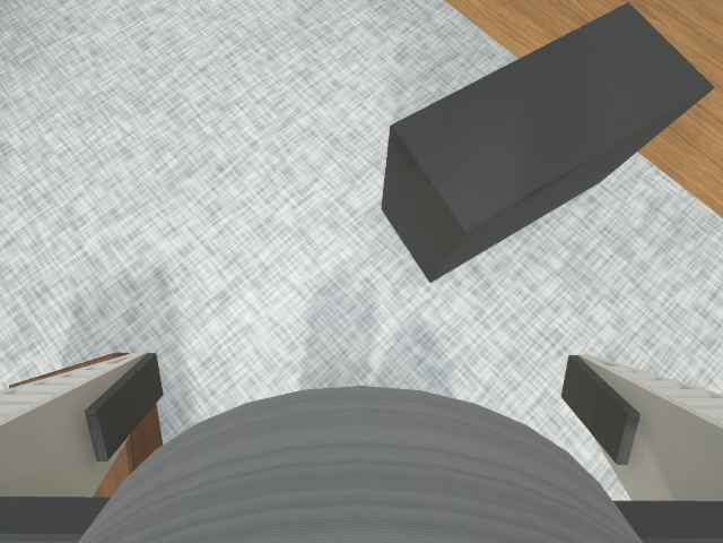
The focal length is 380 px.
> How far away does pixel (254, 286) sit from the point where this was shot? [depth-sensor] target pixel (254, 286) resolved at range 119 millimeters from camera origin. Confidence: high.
119 millimeters
